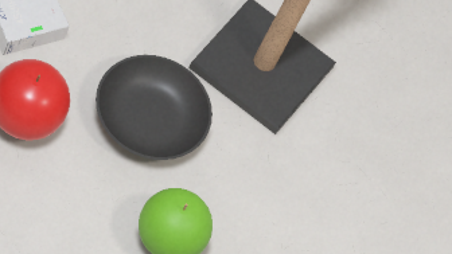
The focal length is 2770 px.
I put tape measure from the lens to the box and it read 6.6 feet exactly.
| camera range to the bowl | 6.6 feet |
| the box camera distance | 6.6 feet |
